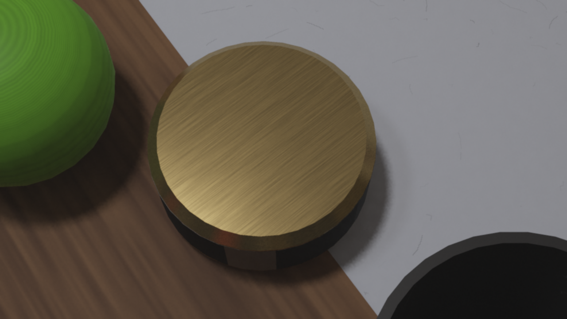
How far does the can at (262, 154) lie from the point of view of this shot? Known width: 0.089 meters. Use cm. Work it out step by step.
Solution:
Physical size ≈ 8.9 cm (your figure)
Endpoints: (150, 127), (369, 182)
Size in the image = √((369 - 150)² + (182 - 127)²) = 226 px
Focal length ≈ 820 px
Depth = focal length × physical size / size in the image = 820 × 8.9 / 226 = 32.3 cm
